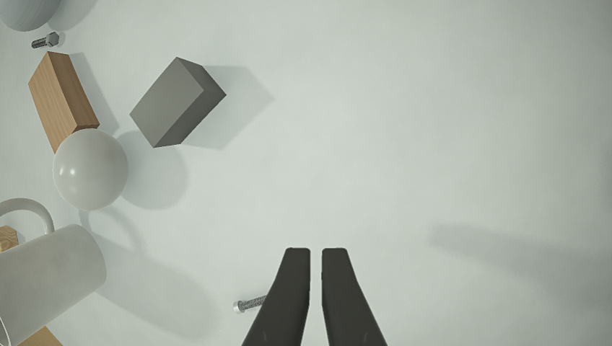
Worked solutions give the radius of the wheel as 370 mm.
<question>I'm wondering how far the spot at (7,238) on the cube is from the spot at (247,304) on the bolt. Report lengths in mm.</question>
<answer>About 310 mm.</answer>
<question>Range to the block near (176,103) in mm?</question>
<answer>Maybe 154 mm.</answer>
